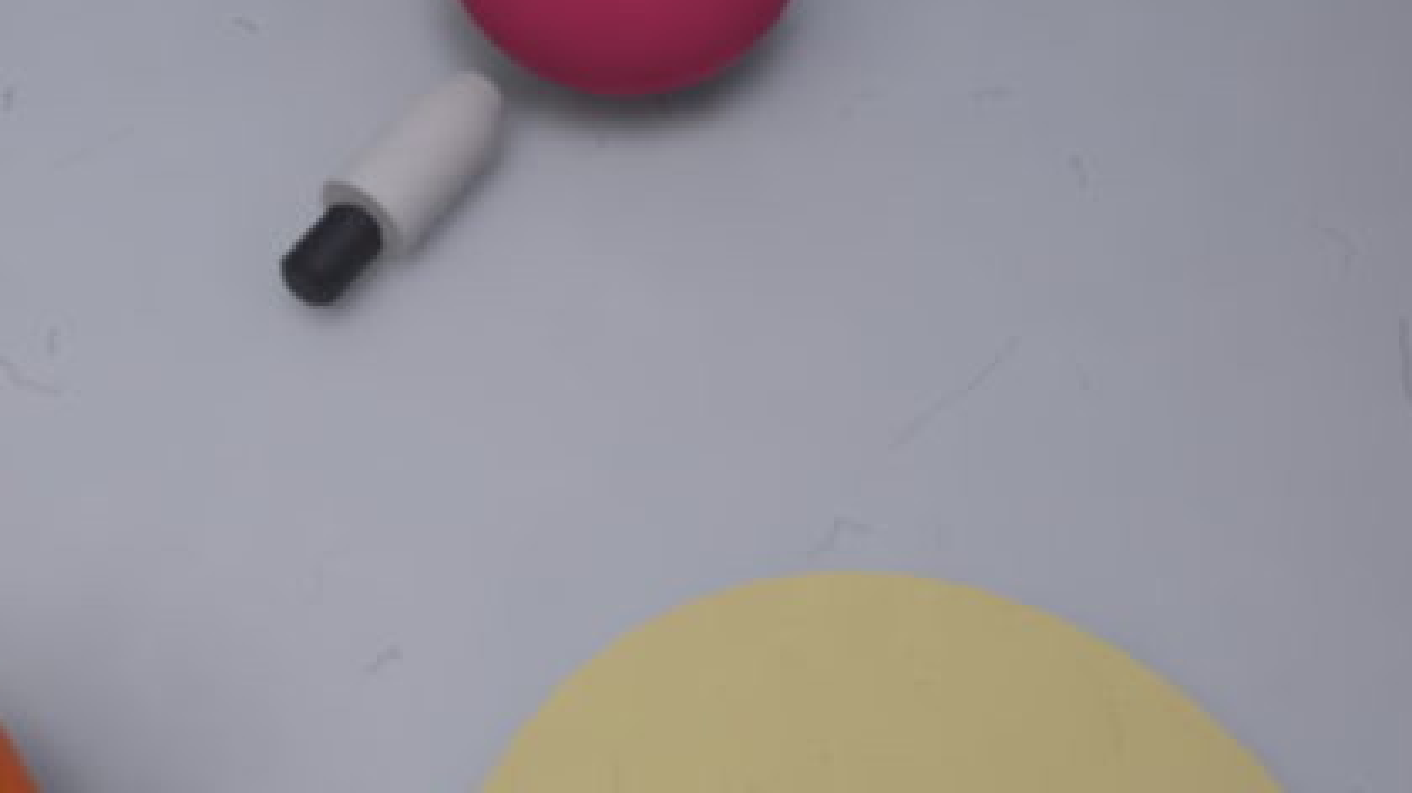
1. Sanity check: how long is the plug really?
approximately 1.7 in
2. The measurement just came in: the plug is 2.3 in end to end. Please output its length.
2.3 in
